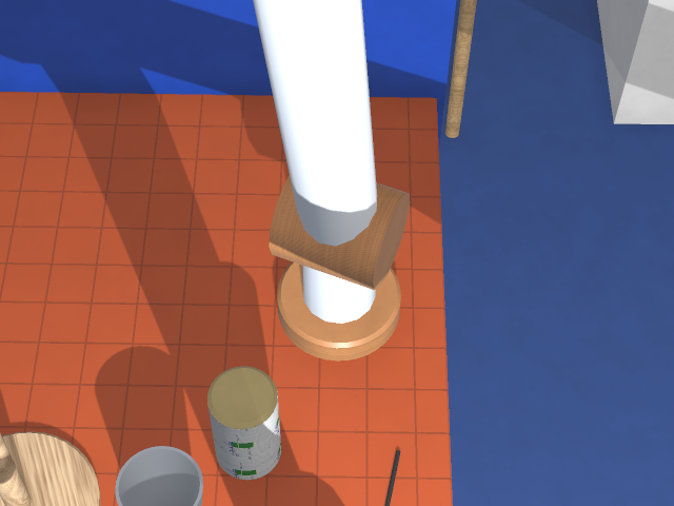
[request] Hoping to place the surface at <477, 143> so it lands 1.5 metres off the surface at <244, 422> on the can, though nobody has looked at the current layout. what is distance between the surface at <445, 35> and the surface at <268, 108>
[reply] 0.24 metres.
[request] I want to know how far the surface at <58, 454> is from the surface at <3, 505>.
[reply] 0.07 metres.
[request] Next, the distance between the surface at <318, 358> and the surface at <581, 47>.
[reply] 1.54 metres.
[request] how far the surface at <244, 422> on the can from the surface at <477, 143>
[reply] 1.47 metres.
